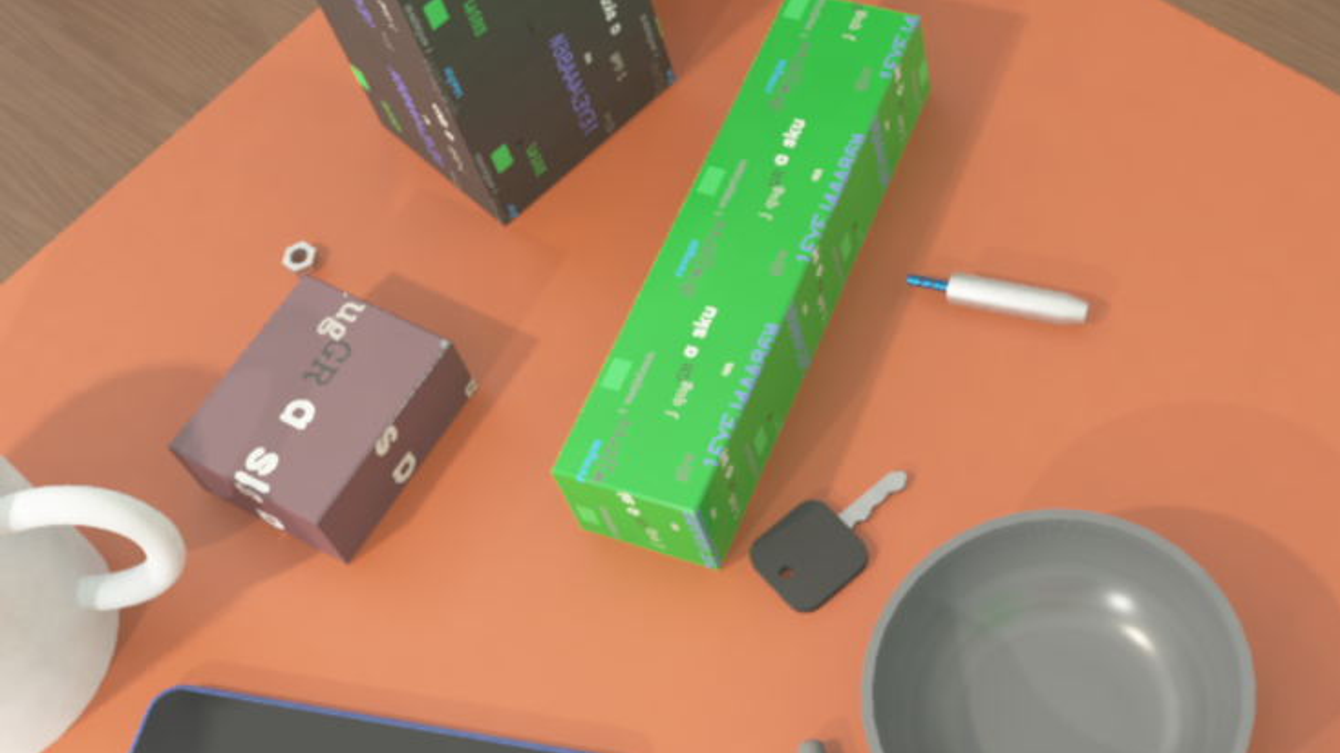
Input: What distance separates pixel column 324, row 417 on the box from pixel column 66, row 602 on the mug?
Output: 85 millimetres
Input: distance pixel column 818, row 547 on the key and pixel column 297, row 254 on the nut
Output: 204 millimetres
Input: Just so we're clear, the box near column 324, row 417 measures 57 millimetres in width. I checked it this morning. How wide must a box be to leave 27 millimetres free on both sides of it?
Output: 111 millimetres
